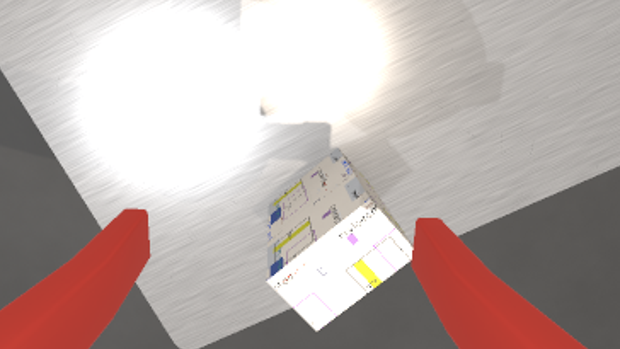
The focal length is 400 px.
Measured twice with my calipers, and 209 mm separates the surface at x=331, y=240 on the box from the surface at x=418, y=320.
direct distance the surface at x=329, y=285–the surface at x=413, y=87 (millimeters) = 171
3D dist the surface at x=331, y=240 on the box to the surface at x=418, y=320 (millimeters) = 209
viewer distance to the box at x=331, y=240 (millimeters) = 232
